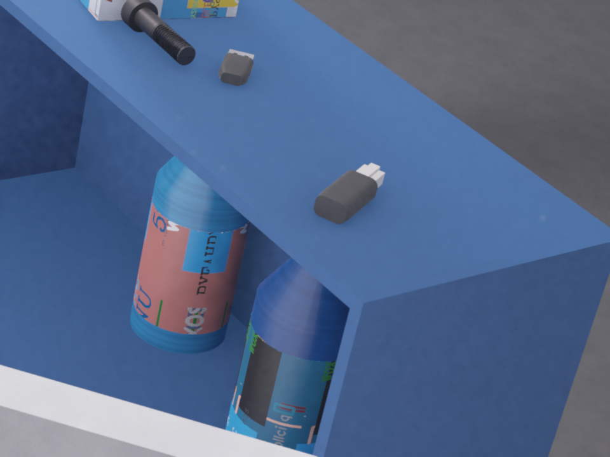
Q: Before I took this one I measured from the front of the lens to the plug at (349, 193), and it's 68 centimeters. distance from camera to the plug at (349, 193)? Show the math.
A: Depth = 68.0 cm (given)
There's nothing to calculate: the depth is 68.0 cm.
